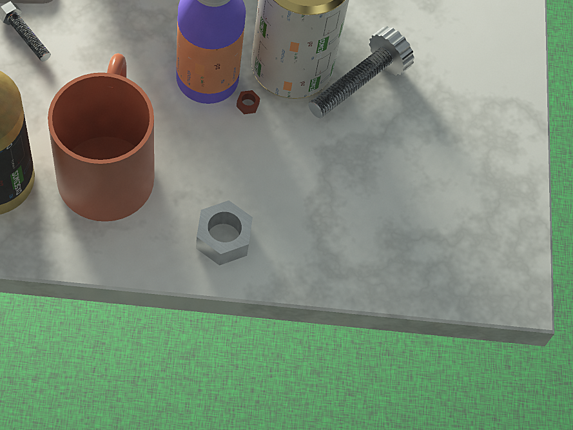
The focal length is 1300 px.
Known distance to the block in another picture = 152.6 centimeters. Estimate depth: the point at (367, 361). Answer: 185 centimeters
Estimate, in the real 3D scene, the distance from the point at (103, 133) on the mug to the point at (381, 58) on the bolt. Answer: 22.6 centimeters
